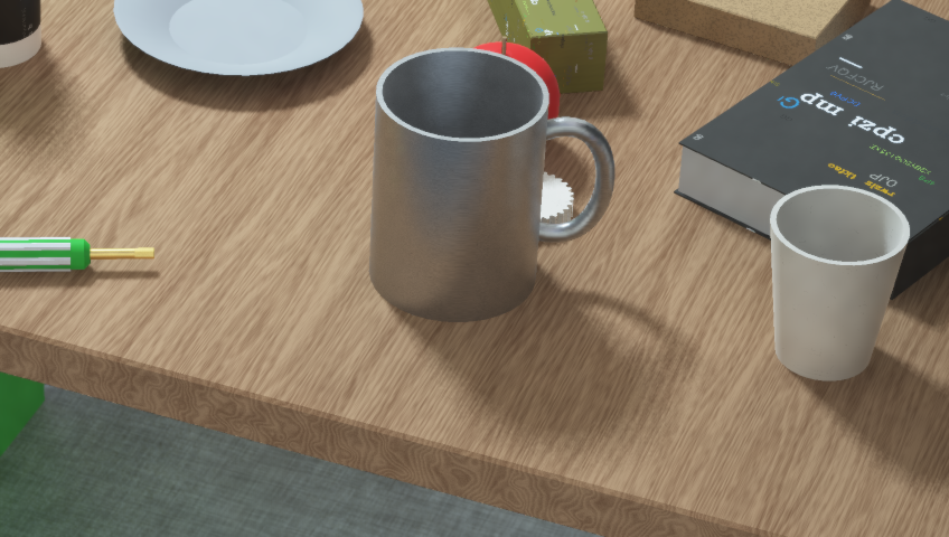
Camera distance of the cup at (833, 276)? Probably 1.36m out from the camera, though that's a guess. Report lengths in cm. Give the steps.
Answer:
Real size ≈ 6.0 cm
Endpoints: (772, 283), (894, 283)
Apparent size = 894 − 772 = 122 px
Focal length ≈ 3430 px
Depth = focal length × real size / apparent size = 3430 × 6.0 / 122 = 168.7 cm
